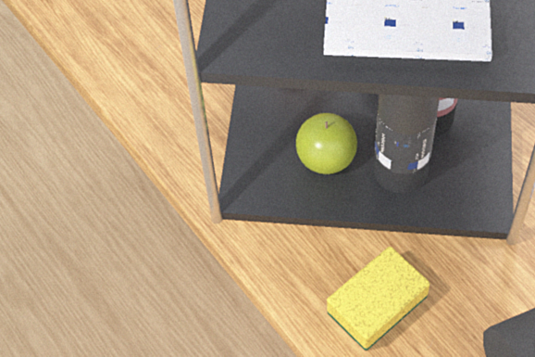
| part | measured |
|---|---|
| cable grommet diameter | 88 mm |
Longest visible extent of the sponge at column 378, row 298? I make the sponge at column 378, row 298 about 95 mm.
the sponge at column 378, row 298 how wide 64 mm
